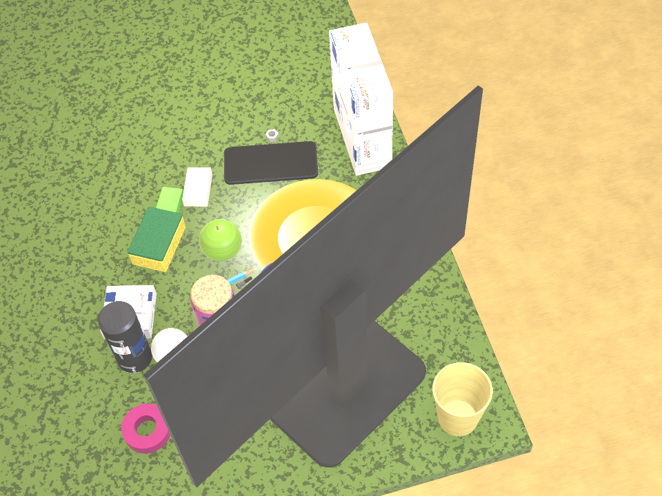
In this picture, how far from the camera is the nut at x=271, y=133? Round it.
Estimated at 176 cm.
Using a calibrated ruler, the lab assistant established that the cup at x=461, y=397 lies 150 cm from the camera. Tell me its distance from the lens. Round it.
That's given as 150 cm.
